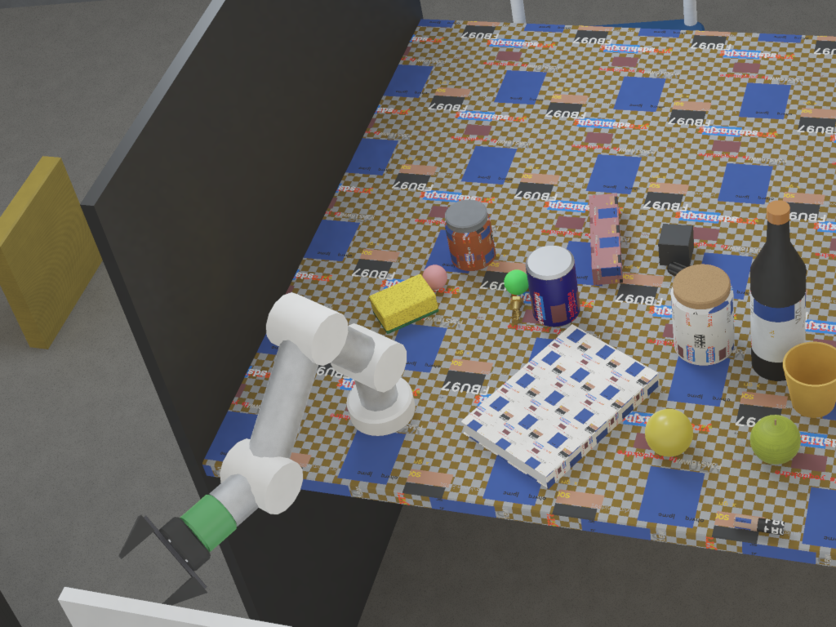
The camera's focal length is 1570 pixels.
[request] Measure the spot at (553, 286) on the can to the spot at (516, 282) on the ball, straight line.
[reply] roughly 11 cm
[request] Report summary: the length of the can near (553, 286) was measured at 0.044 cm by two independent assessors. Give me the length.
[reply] It looks closer to 13 cm, so I'd double-check that 0.044 cm.
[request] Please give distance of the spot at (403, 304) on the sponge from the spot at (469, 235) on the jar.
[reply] roughly 15 cm
